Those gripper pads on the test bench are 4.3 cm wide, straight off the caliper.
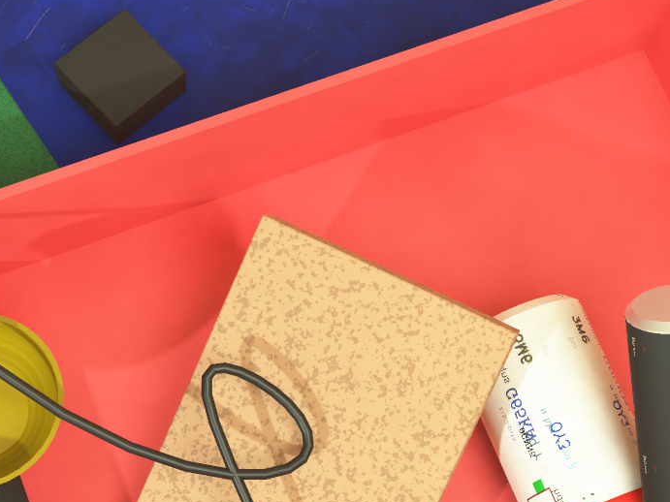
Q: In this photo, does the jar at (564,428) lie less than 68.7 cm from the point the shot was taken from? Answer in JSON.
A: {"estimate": false}
